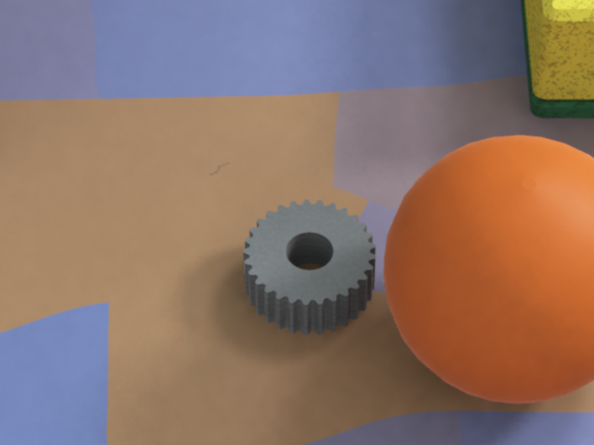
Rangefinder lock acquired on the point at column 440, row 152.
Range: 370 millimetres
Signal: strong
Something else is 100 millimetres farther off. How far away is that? 470 millimetres.
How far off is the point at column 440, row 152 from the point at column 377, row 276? Approx. 33 millimetres.
